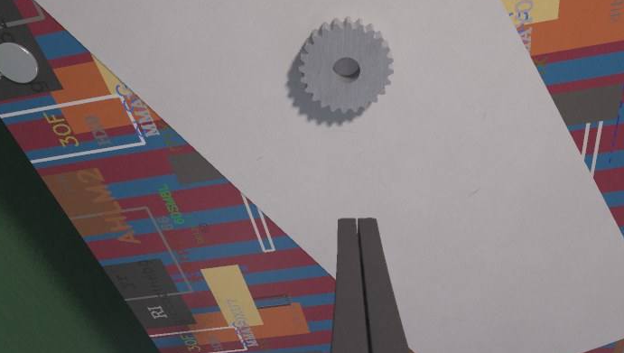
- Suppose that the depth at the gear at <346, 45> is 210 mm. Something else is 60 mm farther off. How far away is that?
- 270 mm
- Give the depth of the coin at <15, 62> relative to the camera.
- roughly 233 mm
